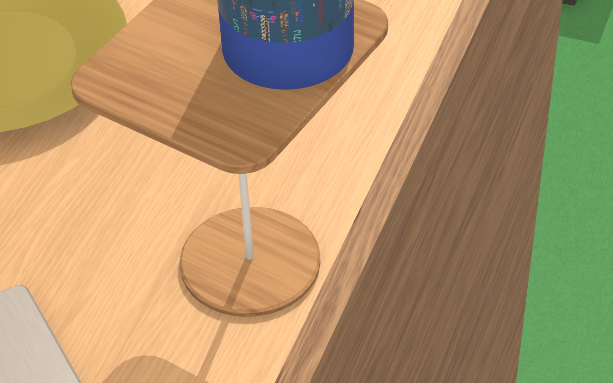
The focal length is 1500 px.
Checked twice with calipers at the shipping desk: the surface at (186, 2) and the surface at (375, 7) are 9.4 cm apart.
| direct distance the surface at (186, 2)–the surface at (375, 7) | 9.4 cm |
